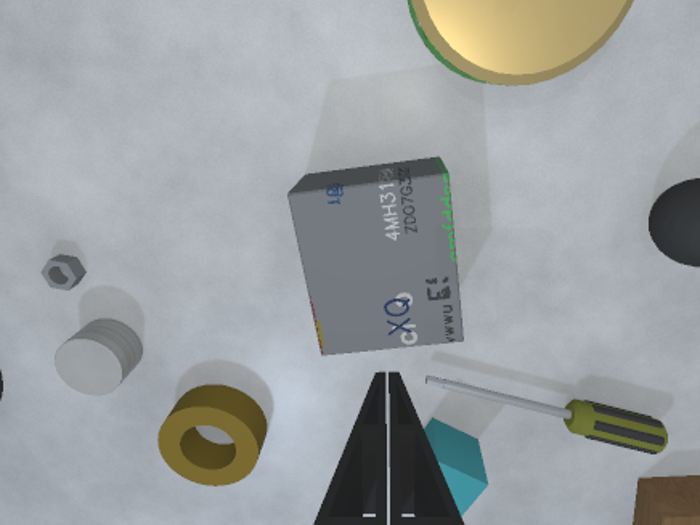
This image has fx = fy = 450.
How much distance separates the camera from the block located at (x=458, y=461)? 9.8 inches
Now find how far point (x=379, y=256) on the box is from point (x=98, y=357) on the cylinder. 6.4 inches
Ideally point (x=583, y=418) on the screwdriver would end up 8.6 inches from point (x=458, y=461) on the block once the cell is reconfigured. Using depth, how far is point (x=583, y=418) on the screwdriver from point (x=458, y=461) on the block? 2.8 inches
